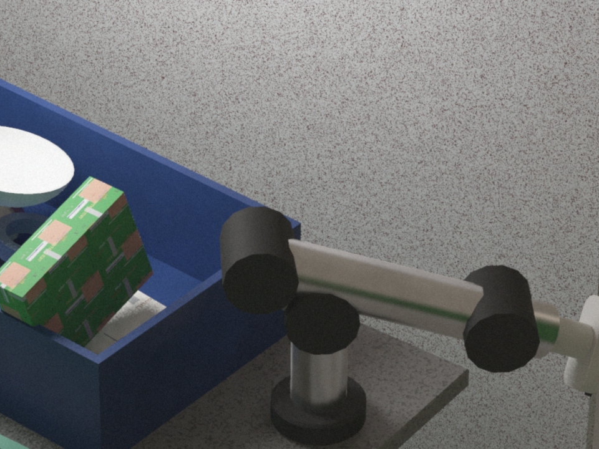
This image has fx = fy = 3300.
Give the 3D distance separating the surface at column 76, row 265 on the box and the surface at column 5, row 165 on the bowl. approx. 0.4 m
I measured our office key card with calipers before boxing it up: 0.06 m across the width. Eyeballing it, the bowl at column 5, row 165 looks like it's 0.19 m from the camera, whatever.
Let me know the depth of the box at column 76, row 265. approx. 4.21 m
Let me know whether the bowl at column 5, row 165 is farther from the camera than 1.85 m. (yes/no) yes
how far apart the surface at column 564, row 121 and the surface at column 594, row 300 approx. 0.37 m
